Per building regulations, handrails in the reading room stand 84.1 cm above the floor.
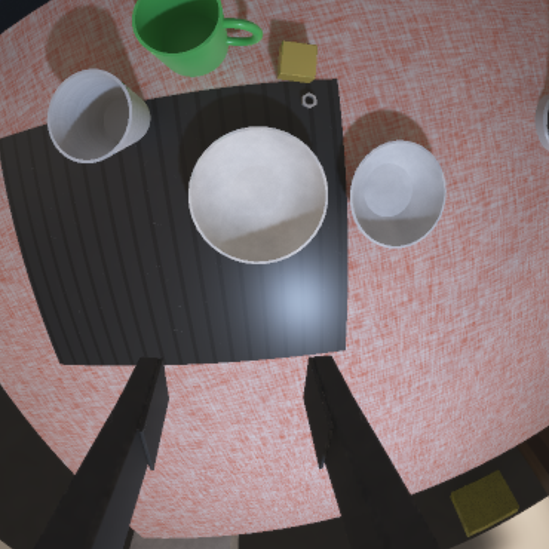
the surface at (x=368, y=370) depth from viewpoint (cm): 51.6
